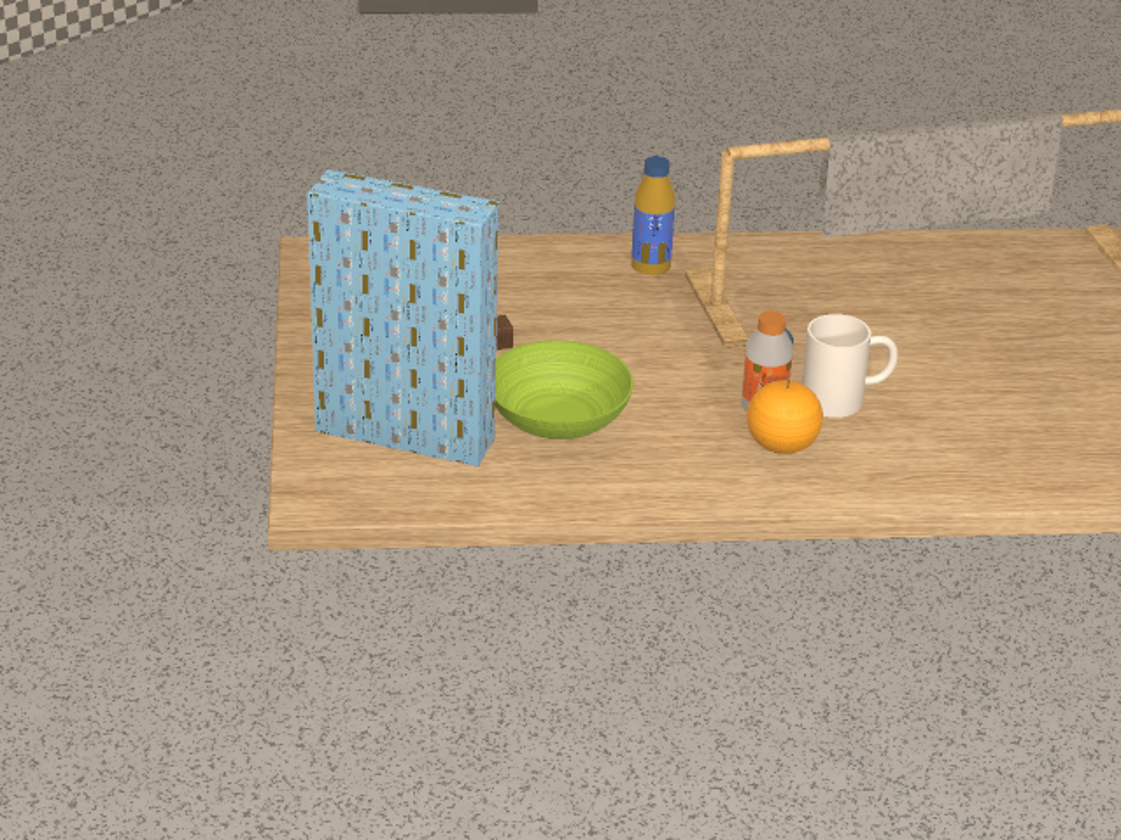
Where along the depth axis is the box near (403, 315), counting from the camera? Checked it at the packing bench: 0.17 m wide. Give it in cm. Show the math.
Actual size = 17.0 cm (your figure)
Edges: (312, 316), (496, 320)
Size in the image = sqrt((496 - 312)**2 + (320 - 316)**2) = 184 px
Focal length ~ 2460 px
Depth = focal length * actual size / size in the image = 2460 * 17.0 / 184 = 227.3 cm
